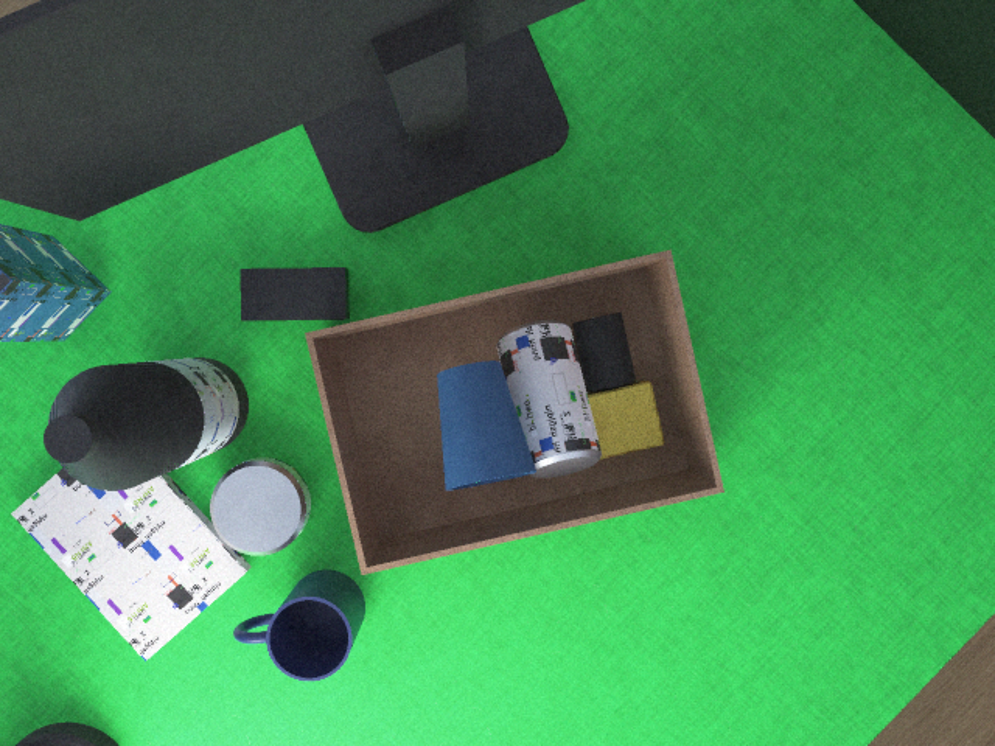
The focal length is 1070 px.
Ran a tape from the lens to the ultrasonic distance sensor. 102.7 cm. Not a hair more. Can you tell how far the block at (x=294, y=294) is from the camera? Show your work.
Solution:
Real size ≈ 4.5 cm
Endpoints: (294, 267), (295, 319)
Size in pixels = √((295 - 294)² + (319 - 267)²) = 52 px
Depth = focal length · real size / size in pixels = 1070 · 4.5 / 52 = 92.6 cm
